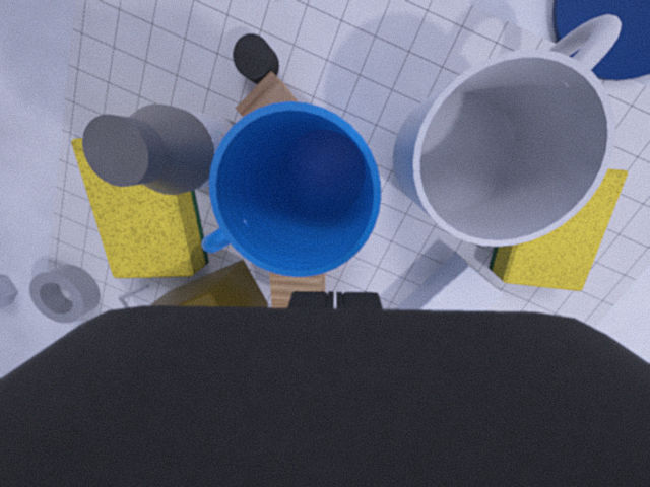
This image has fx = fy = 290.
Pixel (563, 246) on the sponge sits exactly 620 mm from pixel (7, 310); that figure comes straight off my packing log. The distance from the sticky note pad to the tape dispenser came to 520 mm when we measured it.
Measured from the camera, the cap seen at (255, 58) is 232 mm away.
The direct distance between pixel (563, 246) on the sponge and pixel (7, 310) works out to 620 mm.
